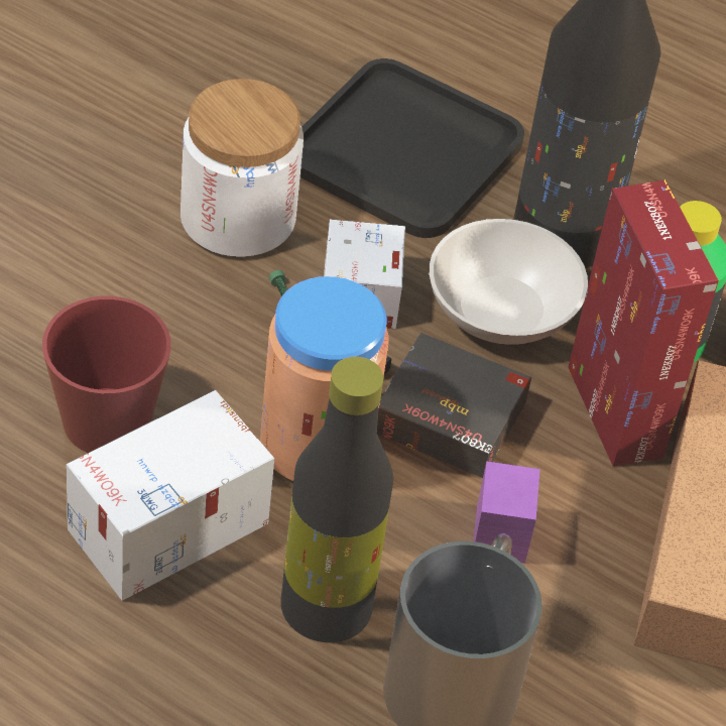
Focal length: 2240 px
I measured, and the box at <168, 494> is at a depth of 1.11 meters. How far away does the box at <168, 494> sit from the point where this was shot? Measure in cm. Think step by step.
Depth ≈ 111.0 cm, as given
So the depth is 111.0 cm.
